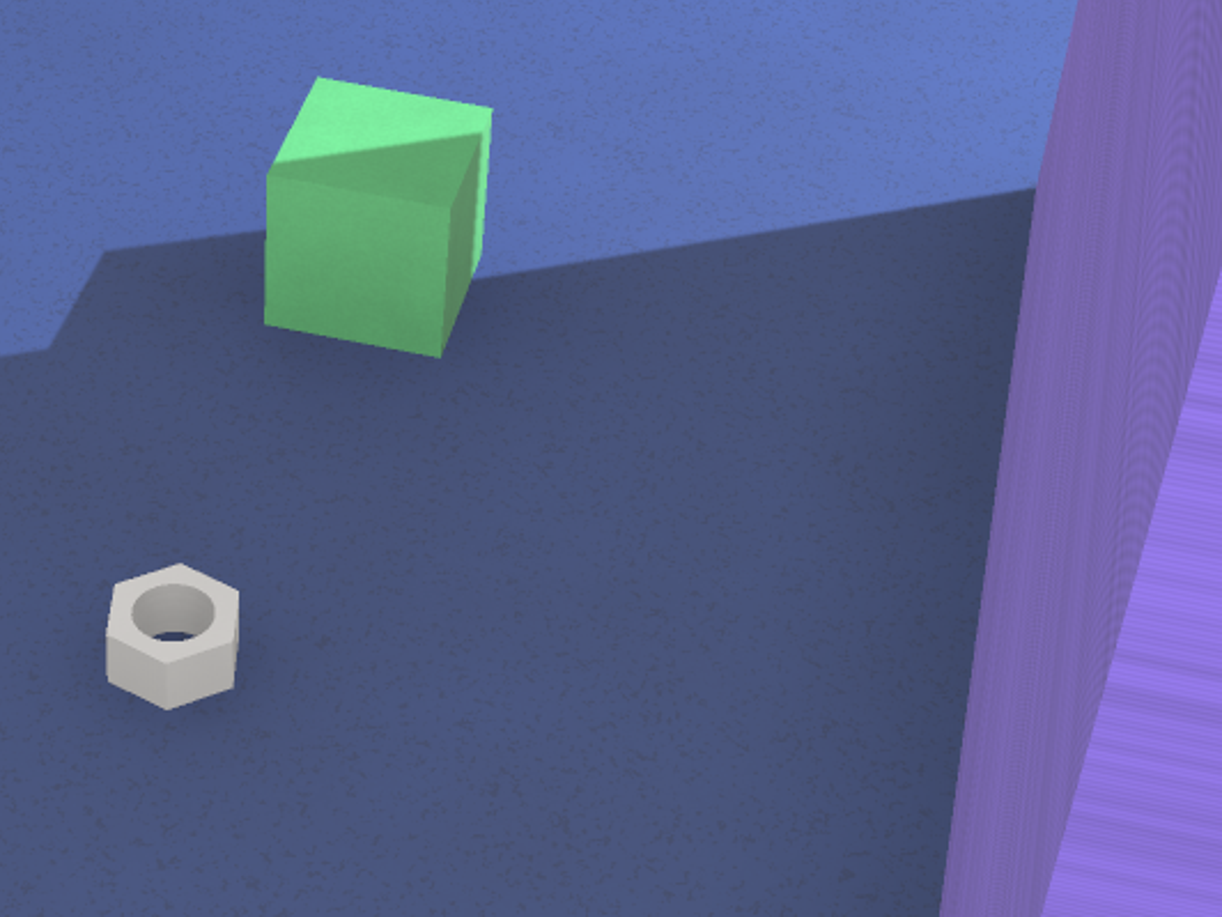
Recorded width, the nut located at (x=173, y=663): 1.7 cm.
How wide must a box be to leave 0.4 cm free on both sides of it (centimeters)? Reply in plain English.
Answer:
Going by the figure you gave, it's 2.5 cm.
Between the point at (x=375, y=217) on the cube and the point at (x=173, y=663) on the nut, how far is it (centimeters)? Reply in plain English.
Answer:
Straight line: 8.4 cm.
